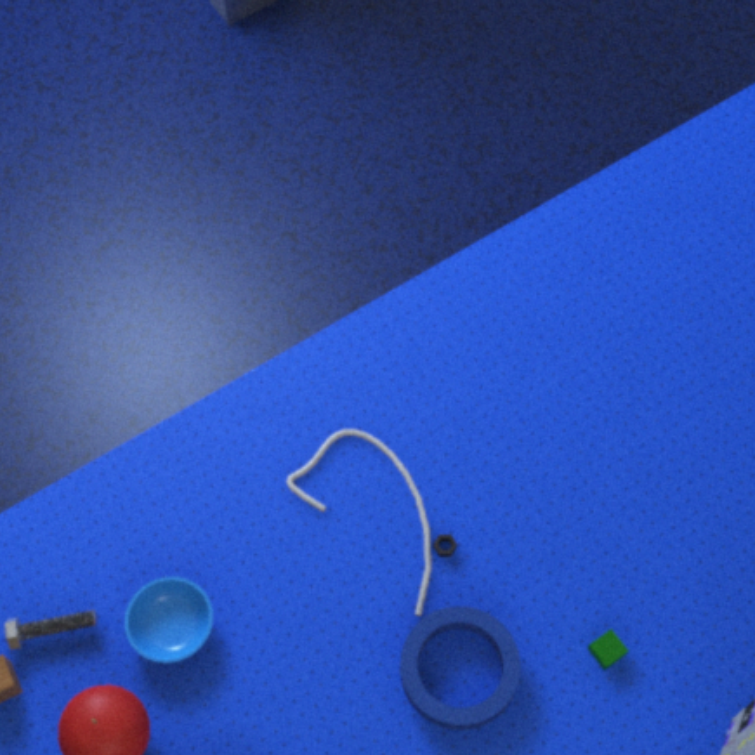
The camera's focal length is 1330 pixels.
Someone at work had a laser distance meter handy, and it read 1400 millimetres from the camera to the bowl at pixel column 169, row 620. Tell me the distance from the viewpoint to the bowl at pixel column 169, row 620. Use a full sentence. Relative to the camera, the bowl at pixel column 169, row 620 sits at a depth of 1400 millimetres.
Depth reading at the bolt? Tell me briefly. Measured from the camera, the bolt is 1381 millimetres away.
